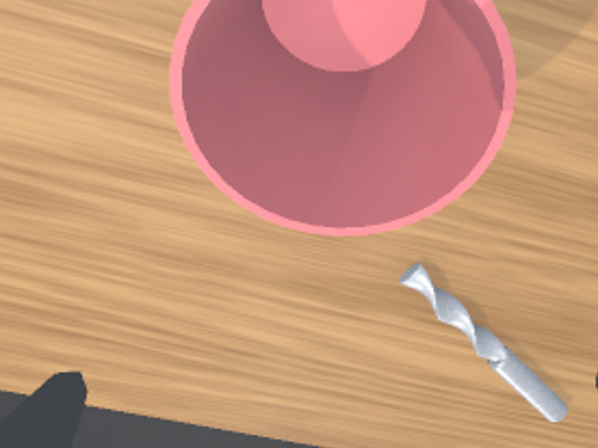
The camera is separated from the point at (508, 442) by 40 cm.
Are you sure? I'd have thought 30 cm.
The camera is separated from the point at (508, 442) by 40 cm.
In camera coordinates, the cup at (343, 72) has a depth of 26 cm.
